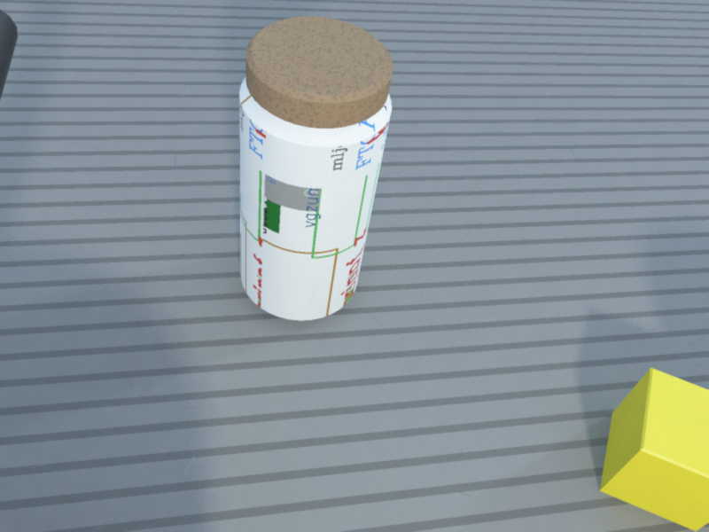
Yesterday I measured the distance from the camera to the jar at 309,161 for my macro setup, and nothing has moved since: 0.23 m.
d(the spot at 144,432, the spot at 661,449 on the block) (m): 0.19
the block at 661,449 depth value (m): 0.24
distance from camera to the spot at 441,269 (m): 0.34
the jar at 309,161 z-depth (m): 0.23
